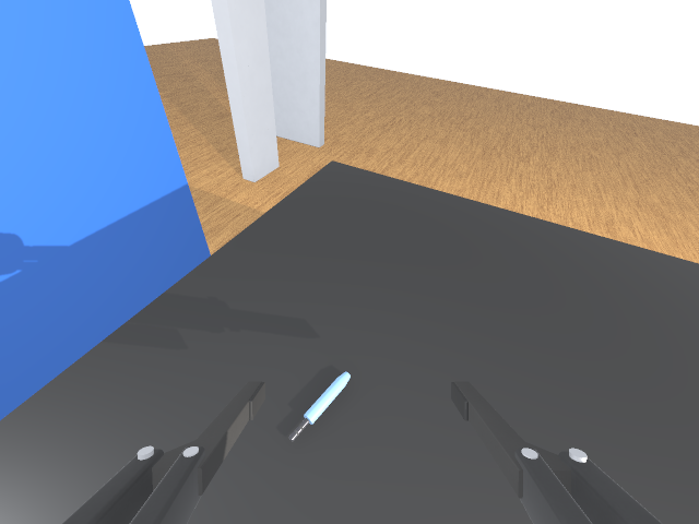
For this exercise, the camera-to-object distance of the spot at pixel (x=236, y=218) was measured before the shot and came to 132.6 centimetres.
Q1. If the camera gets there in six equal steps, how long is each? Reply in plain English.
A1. That comes to 22.1 centimetres.

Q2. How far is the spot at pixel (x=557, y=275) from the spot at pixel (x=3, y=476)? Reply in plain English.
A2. It comes to 40.1 centimetres.

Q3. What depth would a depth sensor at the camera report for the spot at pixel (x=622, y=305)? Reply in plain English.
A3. The camera is 26.3 centimetres from the spot at pixel (x=622, y=305).

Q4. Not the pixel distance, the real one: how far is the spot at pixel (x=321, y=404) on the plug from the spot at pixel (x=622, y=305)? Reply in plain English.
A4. I get 27.2 centimetres.

